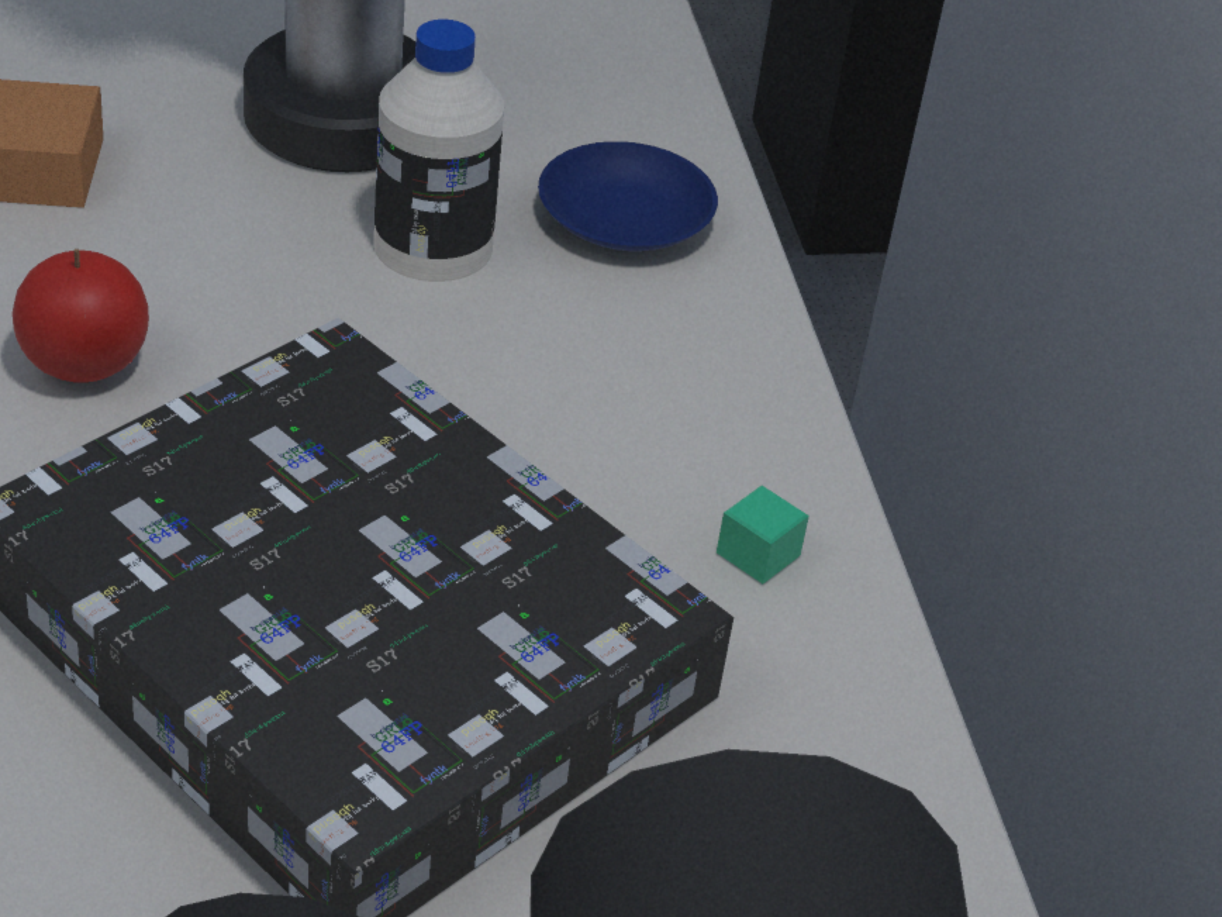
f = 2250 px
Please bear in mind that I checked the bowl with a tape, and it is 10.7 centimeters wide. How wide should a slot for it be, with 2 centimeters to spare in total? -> That comes to 12.7 centimeters.
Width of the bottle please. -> 6.9 centimeters
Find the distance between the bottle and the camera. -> It's 124.4 centimeters away.
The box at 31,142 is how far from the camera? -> 130.8 centimeters.
